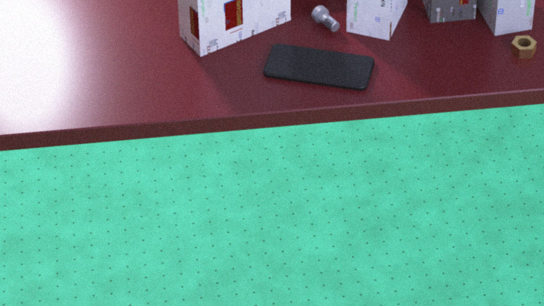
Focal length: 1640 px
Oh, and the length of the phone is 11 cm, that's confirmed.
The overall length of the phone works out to 11 cm.
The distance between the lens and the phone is 171 cm.
